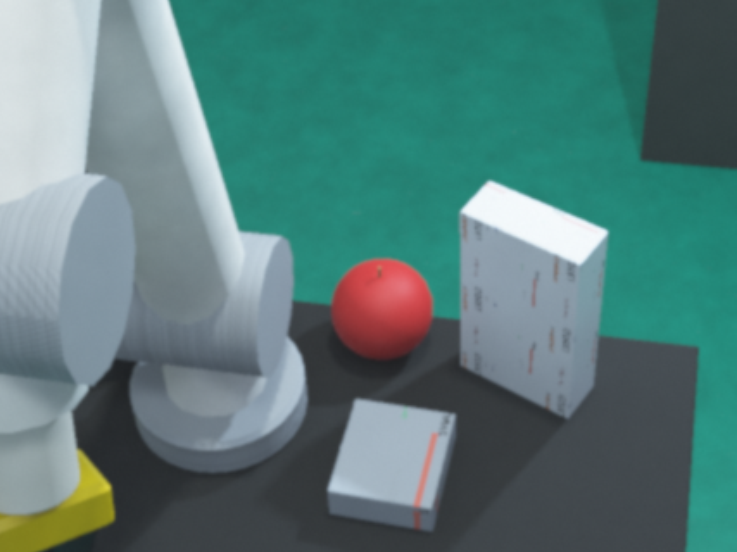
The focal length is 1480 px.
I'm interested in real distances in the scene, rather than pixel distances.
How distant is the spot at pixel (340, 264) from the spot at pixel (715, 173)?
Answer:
59 cm.
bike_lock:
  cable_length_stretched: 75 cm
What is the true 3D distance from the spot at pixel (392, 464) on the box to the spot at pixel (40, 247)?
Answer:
46 cm.
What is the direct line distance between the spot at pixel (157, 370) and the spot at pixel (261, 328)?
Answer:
15 cm.
